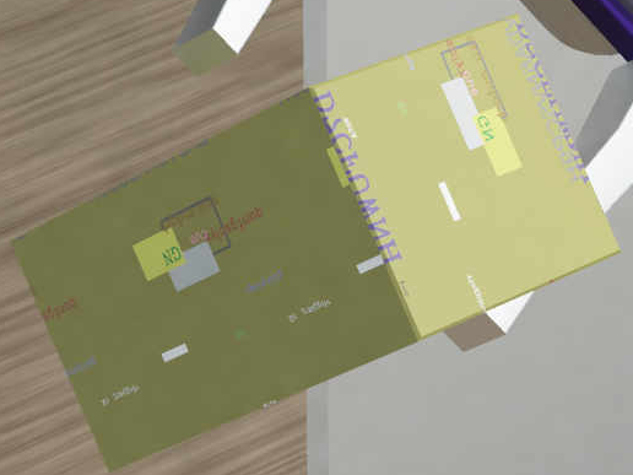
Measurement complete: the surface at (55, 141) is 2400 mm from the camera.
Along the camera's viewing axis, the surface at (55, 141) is 2400 mm out.
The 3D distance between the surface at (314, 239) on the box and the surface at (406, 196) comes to 25 mm.
